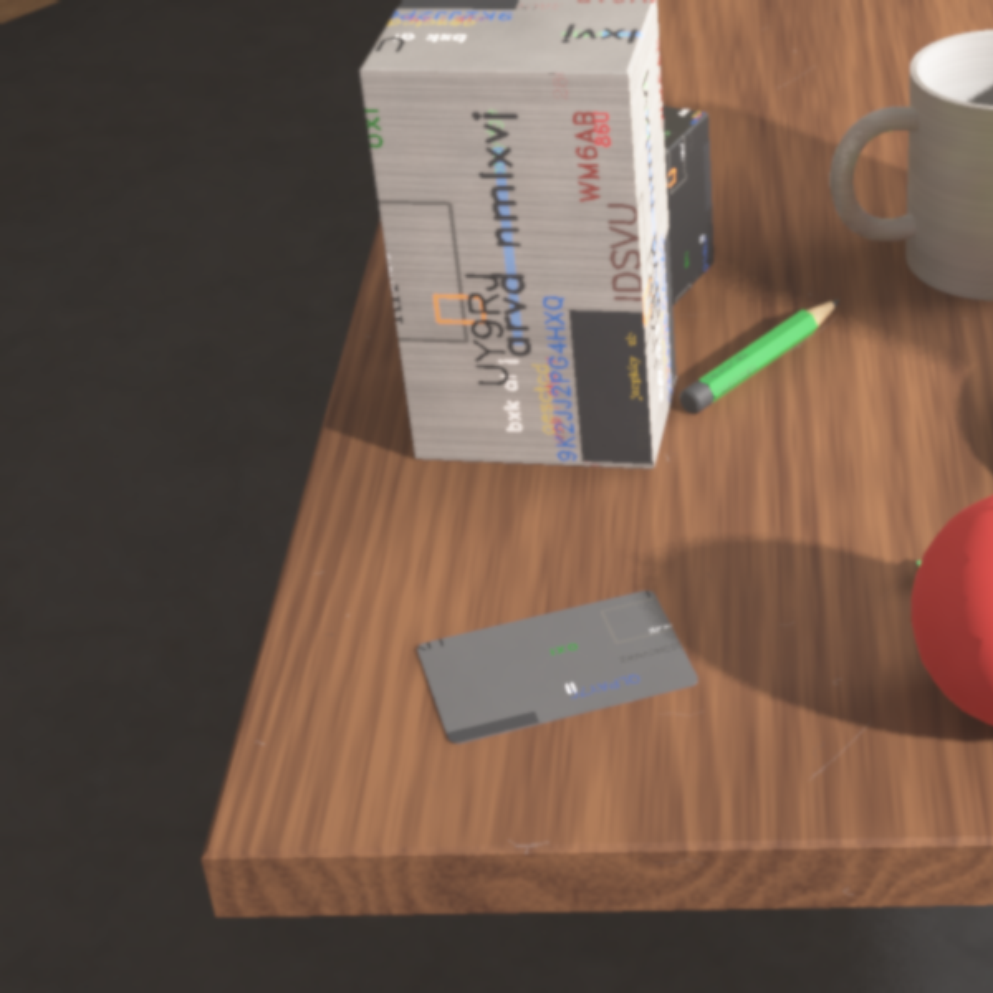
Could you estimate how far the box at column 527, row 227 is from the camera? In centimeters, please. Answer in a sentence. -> That's 75 cm.
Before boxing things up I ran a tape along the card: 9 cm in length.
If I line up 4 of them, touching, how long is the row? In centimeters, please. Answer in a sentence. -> That would be 36 cm.
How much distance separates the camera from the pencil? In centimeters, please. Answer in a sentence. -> The depth is 89 cm.
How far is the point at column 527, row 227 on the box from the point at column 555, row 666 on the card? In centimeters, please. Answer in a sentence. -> I get 17 cm.
